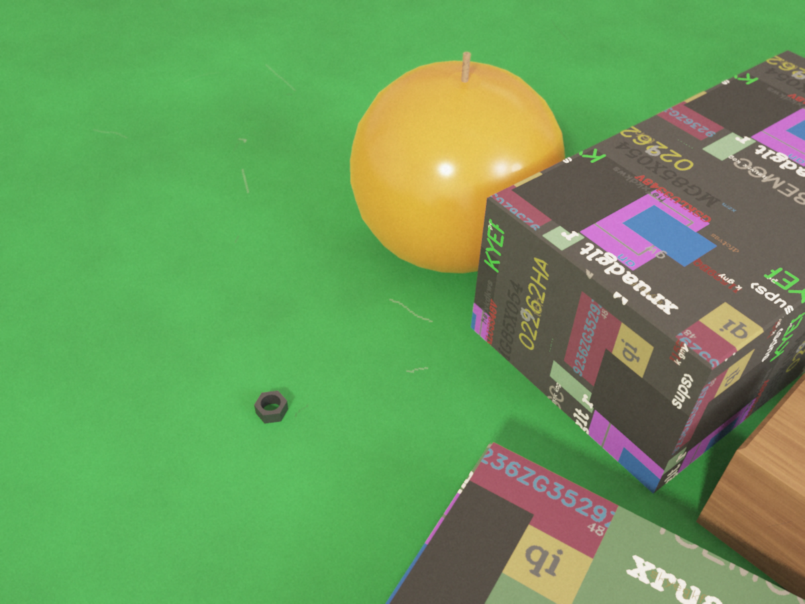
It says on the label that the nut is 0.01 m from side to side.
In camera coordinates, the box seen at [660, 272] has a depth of 0.217 m.
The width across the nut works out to 0.01 m.
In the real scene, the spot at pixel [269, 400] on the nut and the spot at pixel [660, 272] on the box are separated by 0.126 m, point to point.
